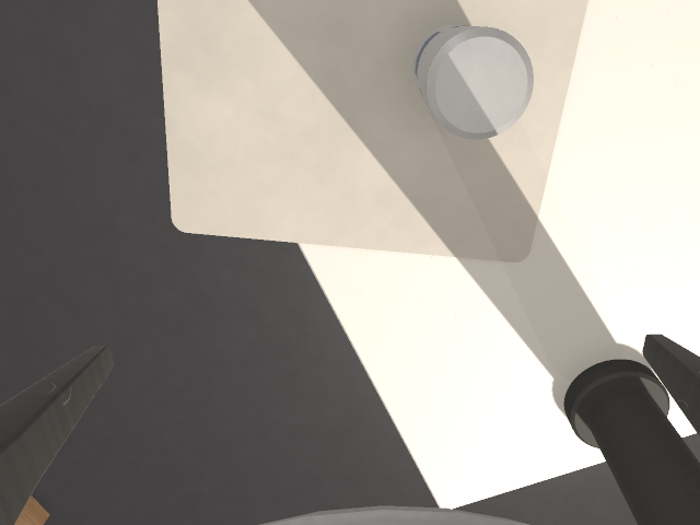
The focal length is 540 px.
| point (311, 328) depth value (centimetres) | 138.3 |
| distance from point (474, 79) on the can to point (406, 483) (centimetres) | 153.1 |
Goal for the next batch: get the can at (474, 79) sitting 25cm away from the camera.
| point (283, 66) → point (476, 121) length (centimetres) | 17.9 |
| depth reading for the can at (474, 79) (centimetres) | 25.6 |
